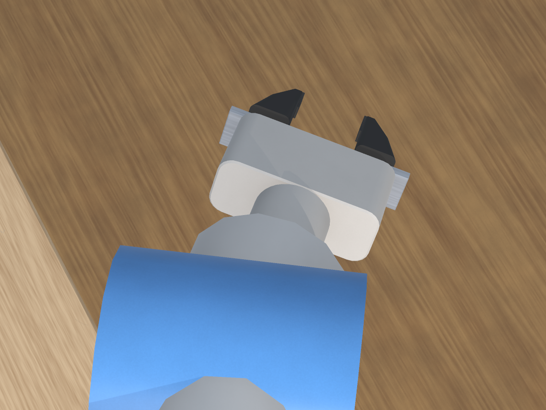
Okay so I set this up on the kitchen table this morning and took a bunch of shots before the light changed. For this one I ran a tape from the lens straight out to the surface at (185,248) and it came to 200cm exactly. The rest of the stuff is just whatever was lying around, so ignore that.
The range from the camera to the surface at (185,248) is 200cm.
